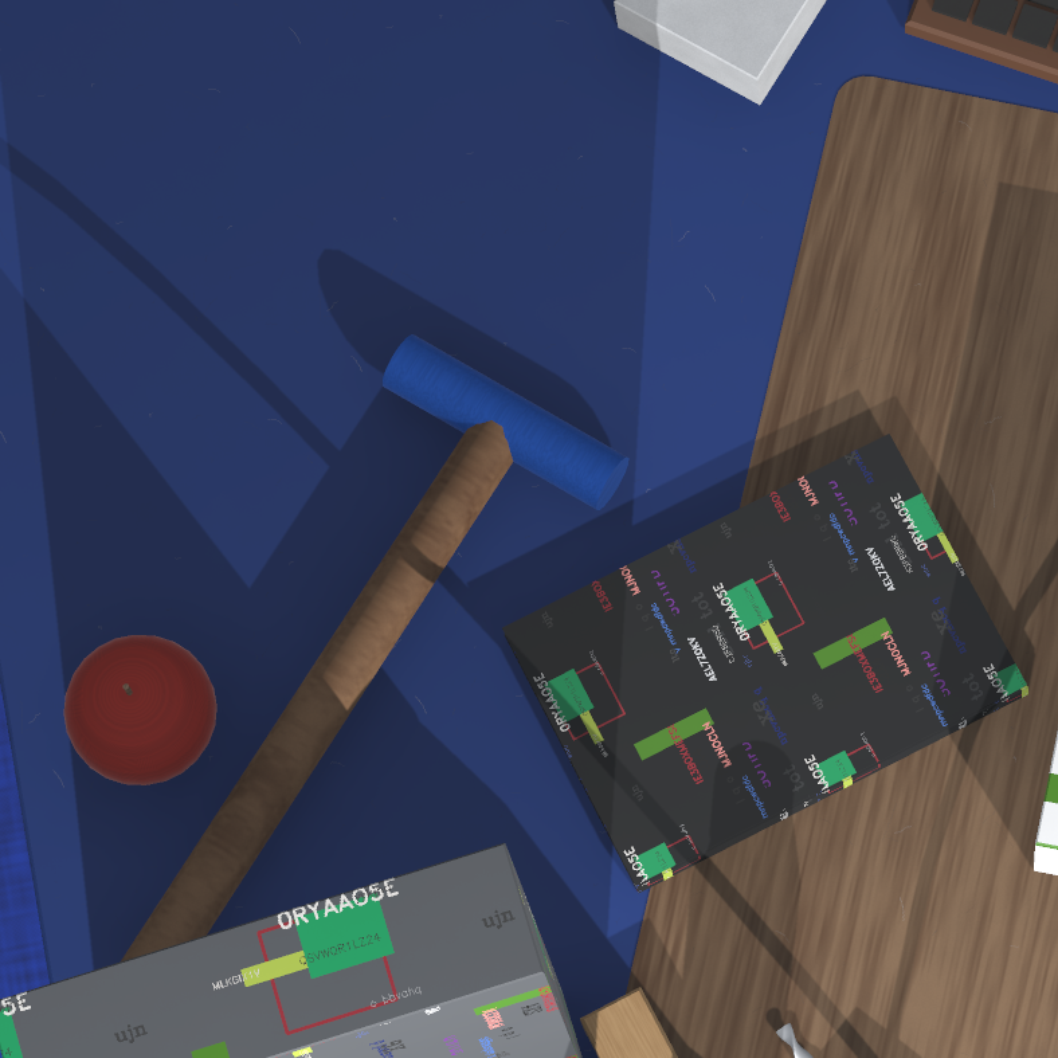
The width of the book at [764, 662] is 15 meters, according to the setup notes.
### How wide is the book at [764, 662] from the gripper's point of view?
15 meters can't be right. It looks like about 0.13 meters.

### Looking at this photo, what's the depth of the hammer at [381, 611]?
2.21 meters

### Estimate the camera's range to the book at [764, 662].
2.21 meters

